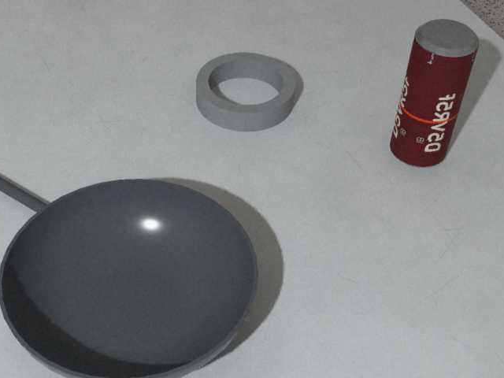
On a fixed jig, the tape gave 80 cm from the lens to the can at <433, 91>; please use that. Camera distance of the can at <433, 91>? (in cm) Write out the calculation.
Depth ≈ 80.0 cm (as stated)
No estimate is needed, so the answer is 80.0 cm.
